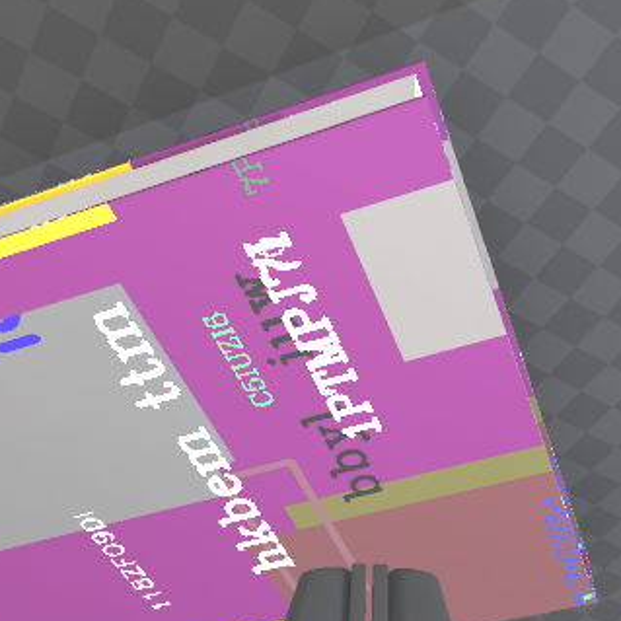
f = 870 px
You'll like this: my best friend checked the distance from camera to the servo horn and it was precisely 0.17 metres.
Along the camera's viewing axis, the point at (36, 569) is 0.2 metres out.
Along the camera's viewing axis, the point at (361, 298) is 0.15 metres out.
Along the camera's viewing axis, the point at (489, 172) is 0.15 metres out.
